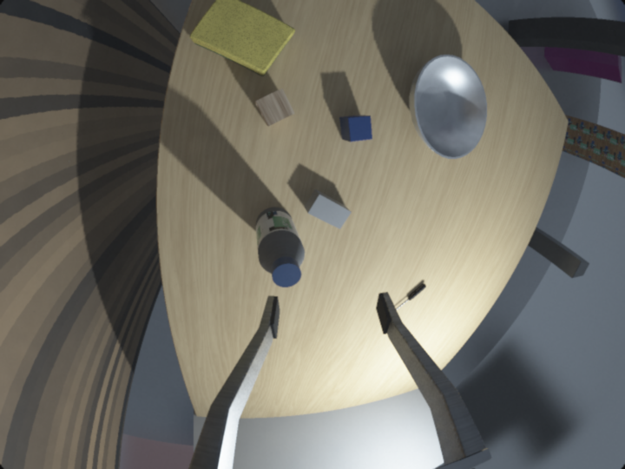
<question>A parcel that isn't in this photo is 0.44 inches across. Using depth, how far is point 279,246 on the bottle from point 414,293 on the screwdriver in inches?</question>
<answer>Approximately 14.6 inches.</answer>
